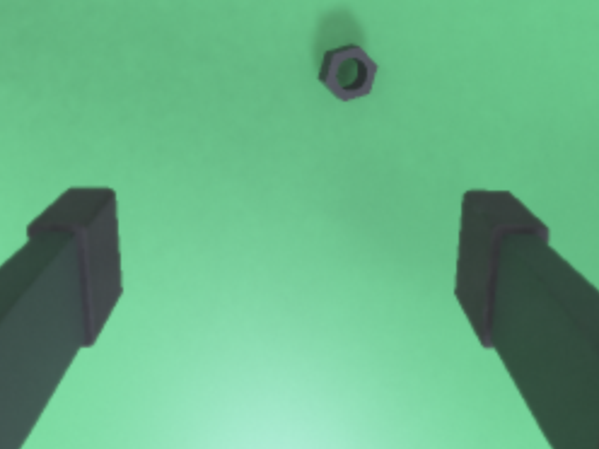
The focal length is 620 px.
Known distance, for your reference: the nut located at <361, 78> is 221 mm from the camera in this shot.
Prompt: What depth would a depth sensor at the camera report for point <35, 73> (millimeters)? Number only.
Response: 194

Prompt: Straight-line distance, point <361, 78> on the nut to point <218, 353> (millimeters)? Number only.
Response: 120

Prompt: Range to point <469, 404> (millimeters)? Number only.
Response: 299

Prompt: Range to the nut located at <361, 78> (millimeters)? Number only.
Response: 221

